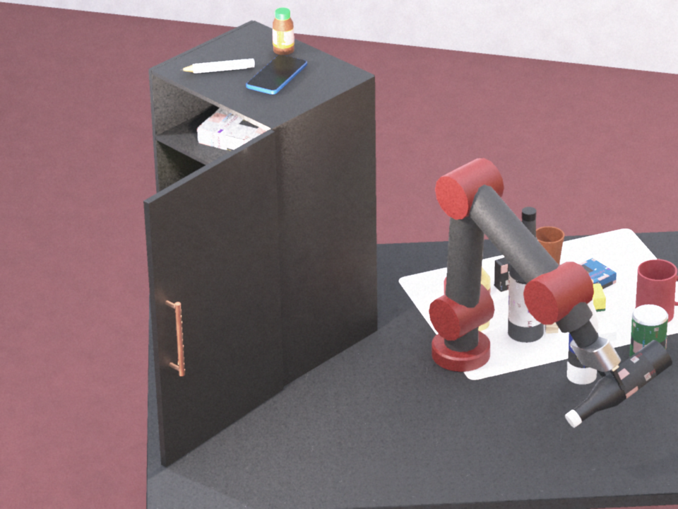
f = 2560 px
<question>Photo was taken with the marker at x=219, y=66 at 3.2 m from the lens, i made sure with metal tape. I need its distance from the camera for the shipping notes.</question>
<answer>3.2 m</answer>
